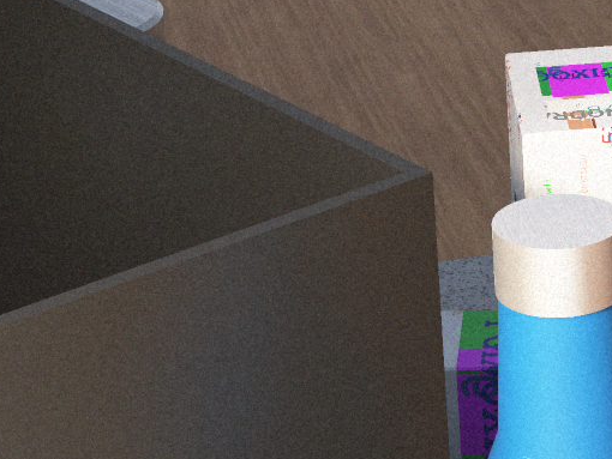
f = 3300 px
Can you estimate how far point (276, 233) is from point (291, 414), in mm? Roughly 49 millimeters
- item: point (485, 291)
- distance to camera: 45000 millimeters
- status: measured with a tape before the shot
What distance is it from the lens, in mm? About 1244 millimeters, going by the photo. Is 45000 millimeters a typo?
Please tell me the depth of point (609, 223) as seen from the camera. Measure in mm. Roughly 745 millimeters
